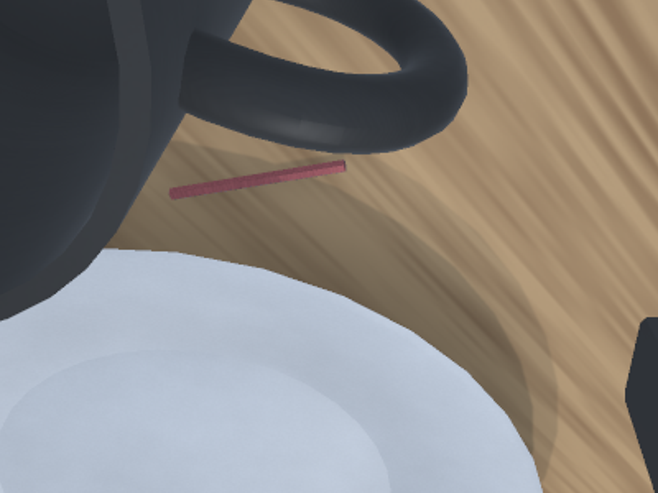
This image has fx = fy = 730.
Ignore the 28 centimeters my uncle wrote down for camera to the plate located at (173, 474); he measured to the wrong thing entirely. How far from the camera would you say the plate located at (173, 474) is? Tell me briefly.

The plate located at (173, 474) sits about 24.1 centimeters away.

